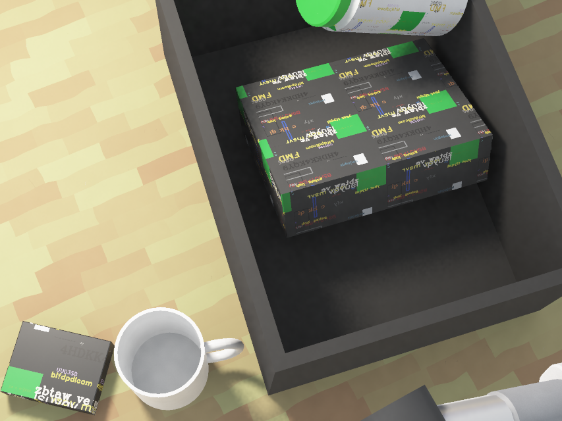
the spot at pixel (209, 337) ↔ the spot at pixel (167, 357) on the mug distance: 0.047 m
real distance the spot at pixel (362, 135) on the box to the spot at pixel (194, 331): 0.249 m
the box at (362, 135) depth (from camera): 0.868 m
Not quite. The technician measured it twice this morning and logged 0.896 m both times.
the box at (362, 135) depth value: 0.896 m
